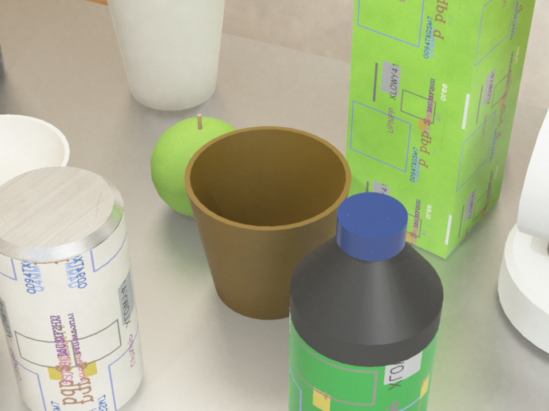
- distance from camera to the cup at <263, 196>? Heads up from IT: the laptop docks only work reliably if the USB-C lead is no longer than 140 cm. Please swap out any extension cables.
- 61.2 cm
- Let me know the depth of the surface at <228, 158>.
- 59.2 cm
